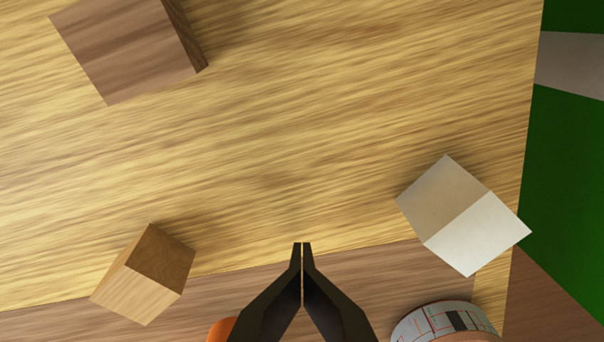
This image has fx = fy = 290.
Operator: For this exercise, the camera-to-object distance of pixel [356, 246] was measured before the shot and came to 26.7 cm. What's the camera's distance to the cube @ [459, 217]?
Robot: 18.9 cm
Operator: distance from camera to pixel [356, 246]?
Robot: 26.7 cm
